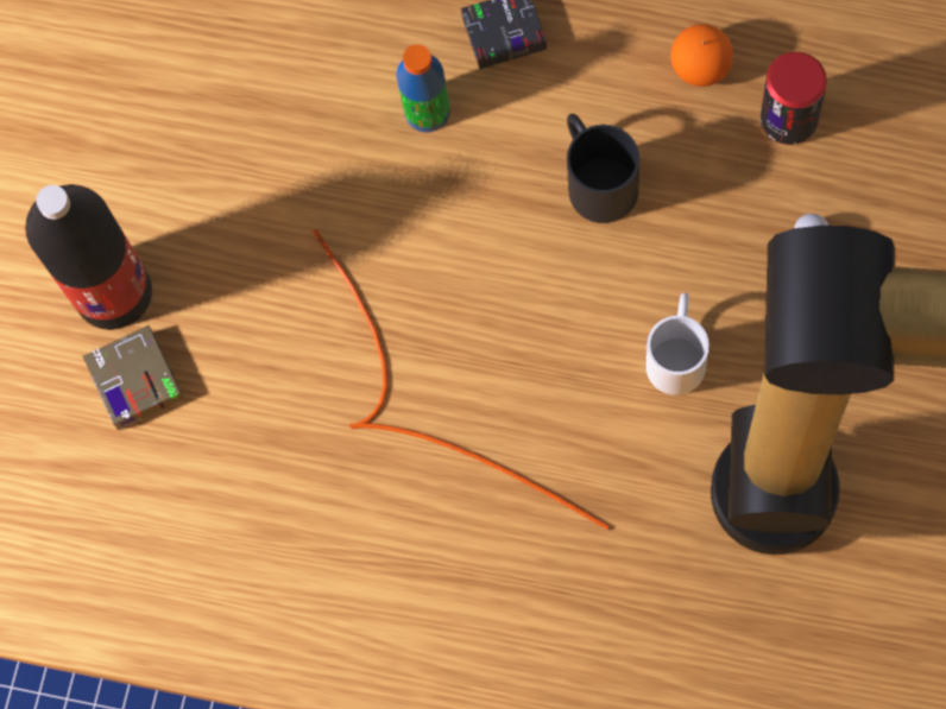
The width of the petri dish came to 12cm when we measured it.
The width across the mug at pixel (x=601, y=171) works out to 8cm.
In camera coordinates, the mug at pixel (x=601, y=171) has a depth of 277cm.
